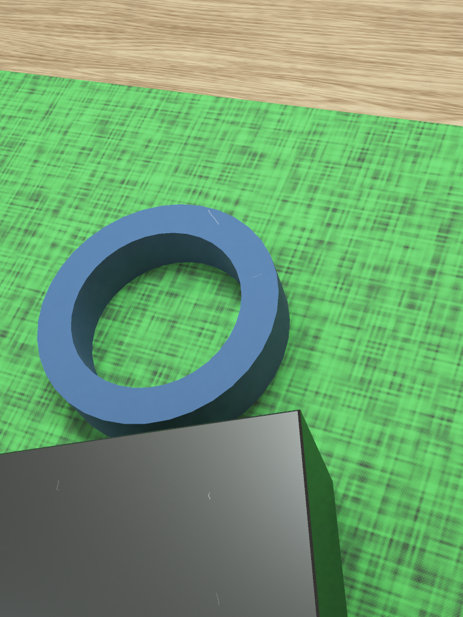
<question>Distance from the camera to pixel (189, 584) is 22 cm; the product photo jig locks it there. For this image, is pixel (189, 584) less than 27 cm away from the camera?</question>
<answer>Yes</answer>
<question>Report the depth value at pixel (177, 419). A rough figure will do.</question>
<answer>Approx. 29 cm</answer>
